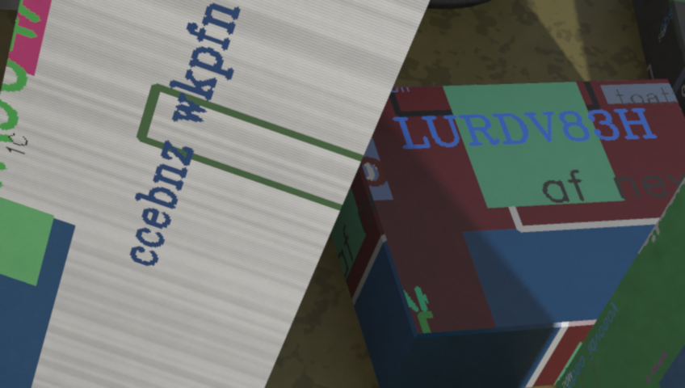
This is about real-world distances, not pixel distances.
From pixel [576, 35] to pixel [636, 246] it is 10.3cm.
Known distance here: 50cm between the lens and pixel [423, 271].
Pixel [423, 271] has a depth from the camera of 50cm.
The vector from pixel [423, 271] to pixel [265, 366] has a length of 14.6cm.
